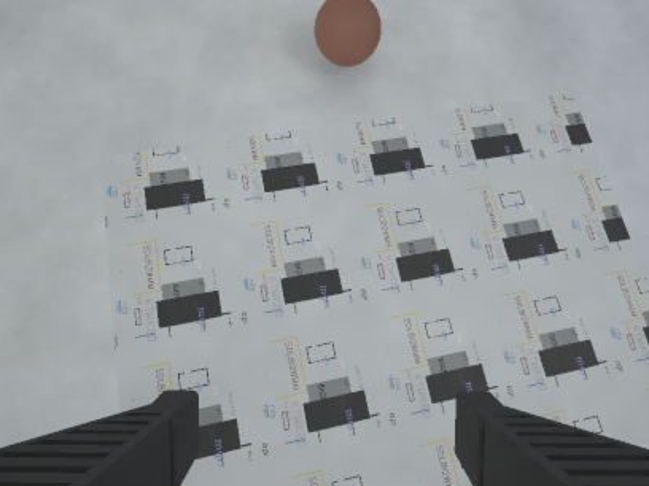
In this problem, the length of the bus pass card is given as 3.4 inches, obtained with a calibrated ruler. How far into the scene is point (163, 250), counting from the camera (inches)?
8.8
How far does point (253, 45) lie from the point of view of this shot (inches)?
10.5
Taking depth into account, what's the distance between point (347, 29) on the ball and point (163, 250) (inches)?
6.2
